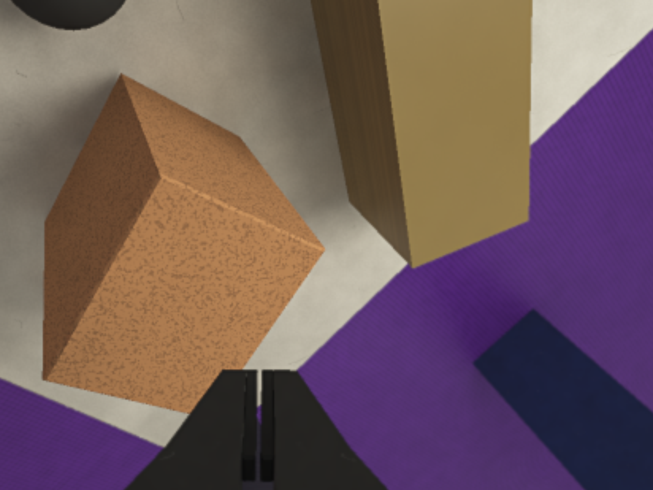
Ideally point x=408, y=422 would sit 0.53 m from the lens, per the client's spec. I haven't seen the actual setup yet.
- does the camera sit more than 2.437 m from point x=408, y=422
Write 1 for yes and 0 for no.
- 0
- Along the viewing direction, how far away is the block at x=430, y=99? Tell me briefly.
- The depth of the block at x=430, y=99 is 0.207 m.
